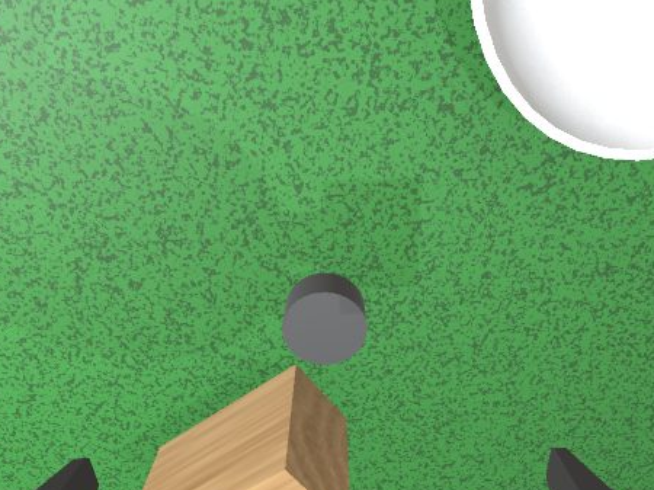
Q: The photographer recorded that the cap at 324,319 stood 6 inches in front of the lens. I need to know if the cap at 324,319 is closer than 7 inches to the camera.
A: yes
